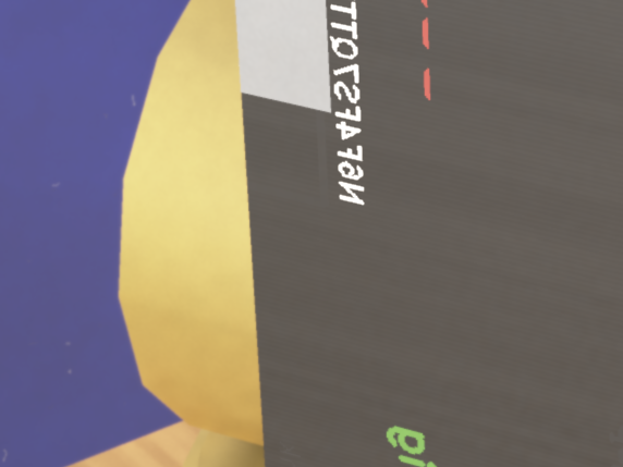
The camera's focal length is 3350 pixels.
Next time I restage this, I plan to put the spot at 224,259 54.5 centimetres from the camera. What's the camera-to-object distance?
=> 63.1 centimetres
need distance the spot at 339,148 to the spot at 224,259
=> 24.5 centimetres
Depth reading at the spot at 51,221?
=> 102 centimetres
